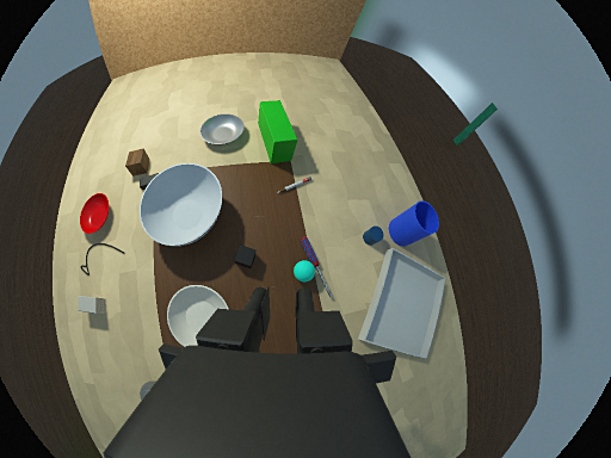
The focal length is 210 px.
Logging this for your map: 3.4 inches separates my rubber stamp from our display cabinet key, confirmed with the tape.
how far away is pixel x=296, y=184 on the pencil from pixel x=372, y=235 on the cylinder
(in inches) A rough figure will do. approximately 8 inches
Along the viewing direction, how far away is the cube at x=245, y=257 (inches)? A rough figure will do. approximately 15 inches
